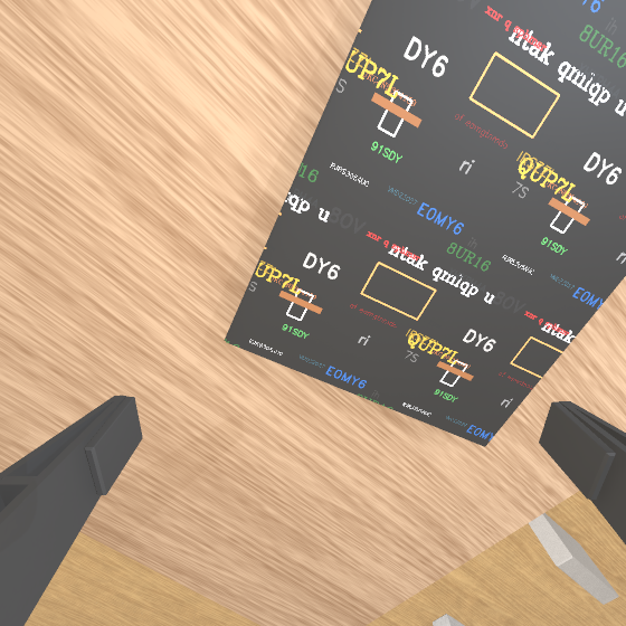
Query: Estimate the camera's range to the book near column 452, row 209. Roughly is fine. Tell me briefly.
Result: Roughly 15 cm.
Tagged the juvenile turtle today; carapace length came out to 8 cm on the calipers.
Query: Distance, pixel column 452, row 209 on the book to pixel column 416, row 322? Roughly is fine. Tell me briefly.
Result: That's roughly 5 cm.
